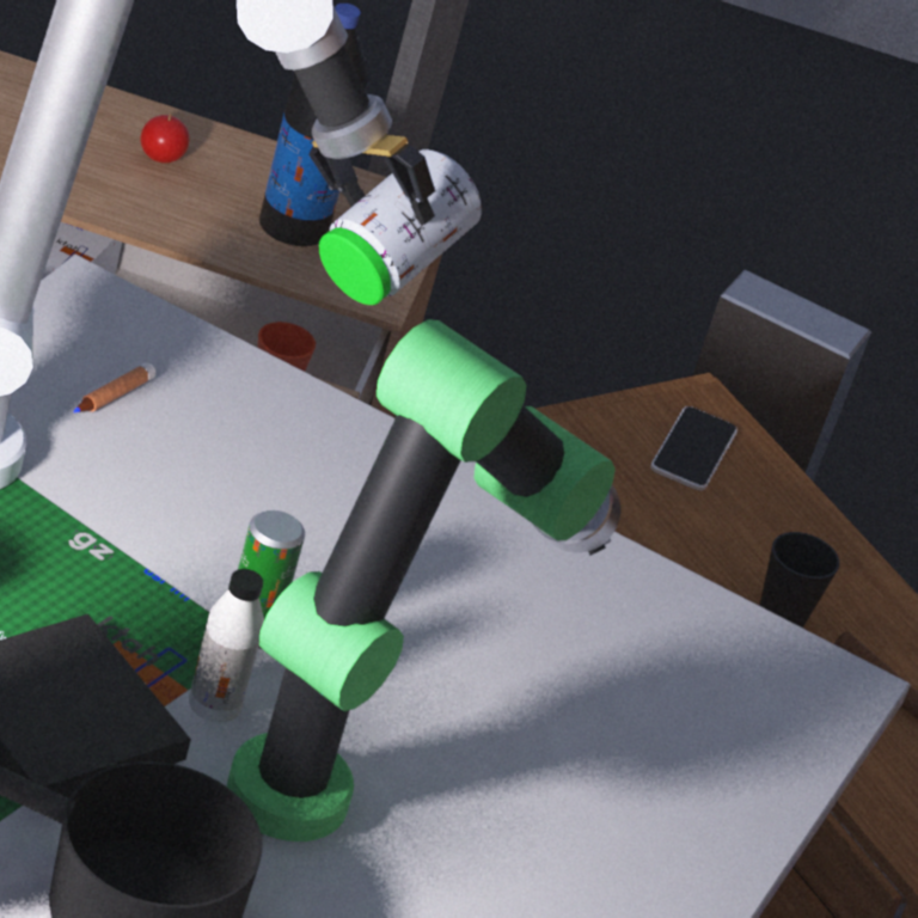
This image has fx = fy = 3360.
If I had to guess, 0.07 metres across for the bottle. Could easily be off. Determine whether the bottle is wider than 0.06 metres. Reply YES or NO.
NO

